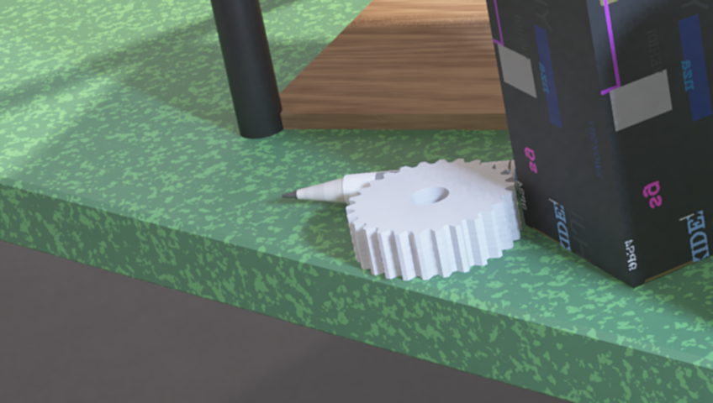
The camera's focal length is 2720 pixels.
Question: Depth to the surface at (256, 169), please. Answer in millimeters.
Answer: around 1003 mm

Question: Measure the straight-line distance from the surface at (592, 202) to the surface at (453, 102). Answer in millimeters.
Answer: around 154 mm

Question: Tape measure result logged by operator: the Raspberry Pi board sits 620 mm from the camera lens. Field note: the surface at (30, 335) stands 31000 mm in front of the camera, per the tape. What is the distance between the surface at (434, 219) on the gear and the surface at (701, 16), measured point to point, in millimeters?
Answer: around 116 mm

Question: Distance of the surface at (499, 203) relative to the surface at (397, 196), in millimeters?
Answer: around 39 mm

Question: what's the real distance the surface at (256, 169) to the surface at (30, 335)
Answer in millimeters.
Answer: around 1333 mm

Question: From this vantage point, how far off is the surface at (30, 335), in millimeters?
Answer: That 31000 mm doesn't fit this picture. I'd estimate 2308 mm.

